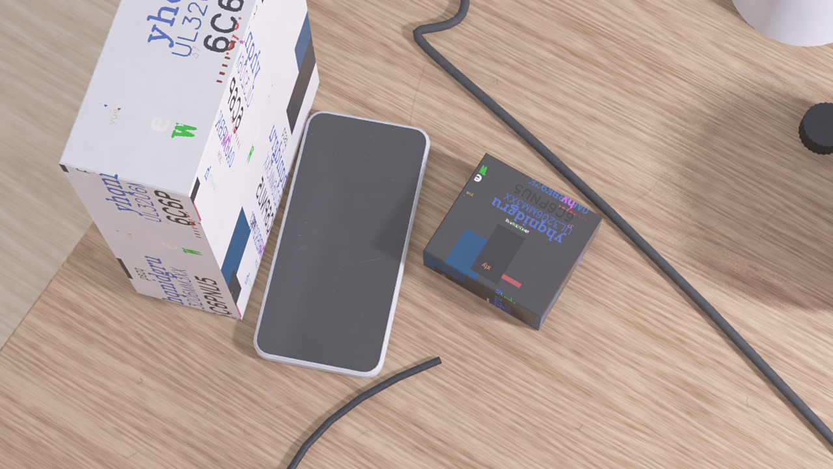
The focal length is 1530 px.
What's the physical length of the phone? 0.154 m
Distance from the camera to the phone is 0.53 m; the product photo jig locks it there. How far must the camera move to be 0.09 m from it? 0.44 m
